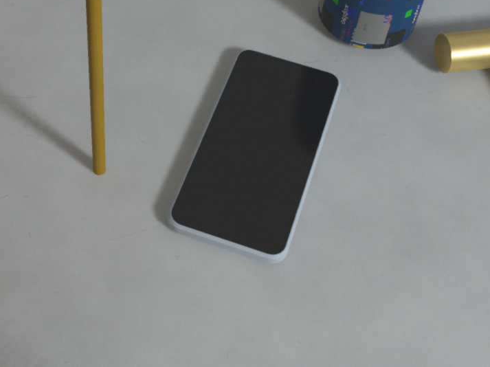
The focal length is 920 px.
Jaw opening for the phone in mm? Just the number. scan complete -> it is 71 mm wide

71

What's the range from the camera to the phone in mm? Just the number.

556

